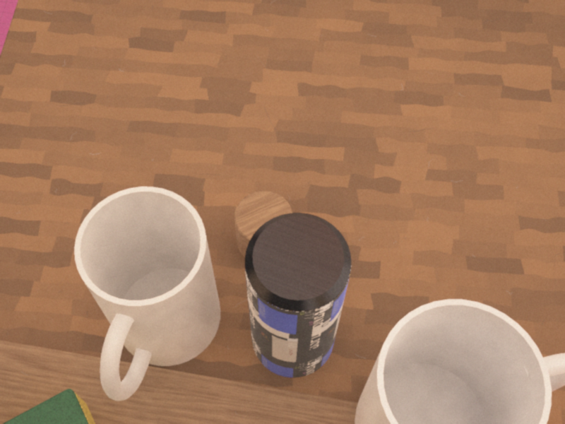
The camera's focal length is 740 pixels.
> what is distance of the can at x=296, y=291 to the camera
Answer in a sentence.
The depth is 35.4 cm.
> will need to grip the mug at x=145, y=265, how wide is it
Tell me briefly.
Looks like 6.7 cm.
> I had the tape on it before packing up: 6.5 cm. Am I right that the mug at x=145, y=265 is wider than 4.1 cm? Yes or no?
yes
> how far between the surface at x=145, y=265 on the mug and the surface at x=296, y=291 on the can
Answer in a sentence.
I get 15.7 cm.
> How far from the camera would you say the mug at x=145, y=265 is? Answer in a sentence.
That's 46.7 cm.
